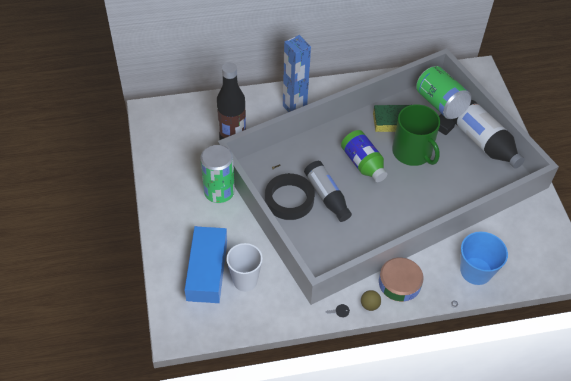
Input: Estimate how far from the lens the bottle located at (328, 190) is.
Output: 1.69 m
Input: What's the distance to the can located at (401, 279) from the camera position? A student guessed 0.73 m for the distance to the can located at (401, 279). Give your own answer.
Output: 1.58 m
